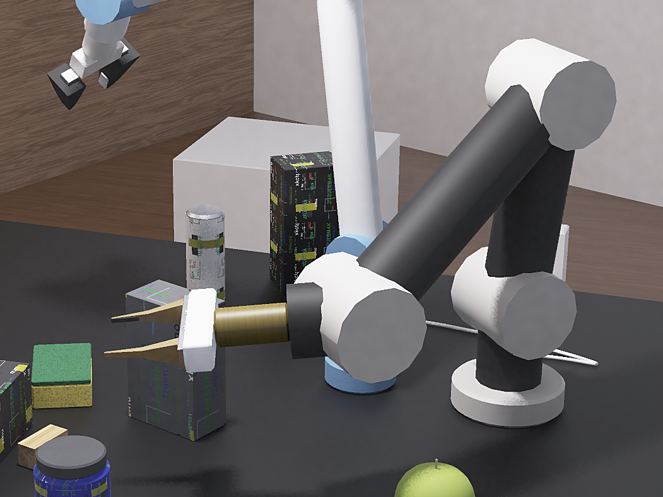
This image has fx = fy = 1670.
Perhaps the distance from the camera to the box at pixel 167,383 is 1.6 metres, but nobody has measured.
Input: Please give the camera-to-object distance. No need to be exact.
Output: about 1.9 metres
